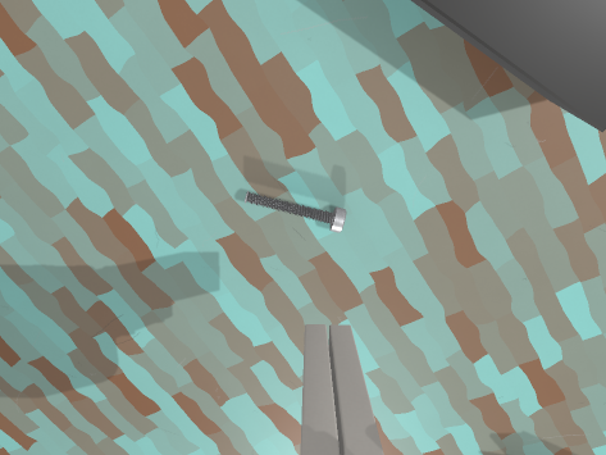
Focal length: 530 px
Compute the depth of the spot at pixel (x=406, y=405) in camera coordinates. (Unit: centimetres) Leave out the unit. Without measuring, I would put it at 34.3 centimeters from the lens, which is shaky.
24.8
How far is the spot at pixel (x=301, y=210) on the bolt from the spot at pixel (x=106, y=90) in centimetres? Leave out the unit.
8.3
